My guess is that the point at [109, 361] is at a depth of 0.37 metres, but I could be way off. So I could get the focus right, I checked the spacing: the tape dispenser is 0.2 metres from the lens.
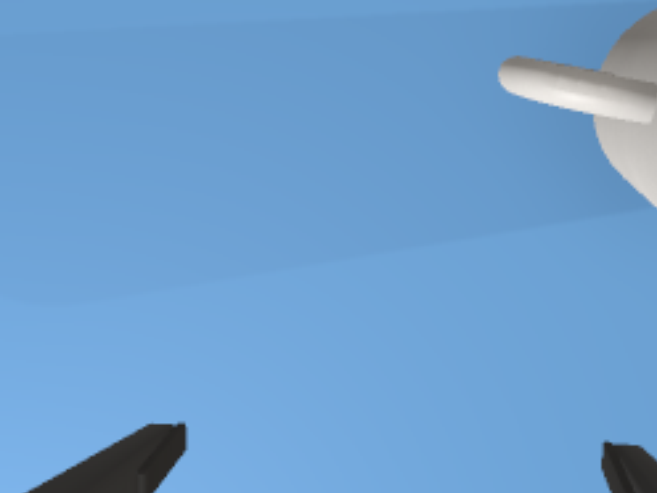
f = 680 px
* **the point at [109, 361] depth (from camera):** 0.3 metres
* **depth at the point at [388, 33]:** 0.24 metres
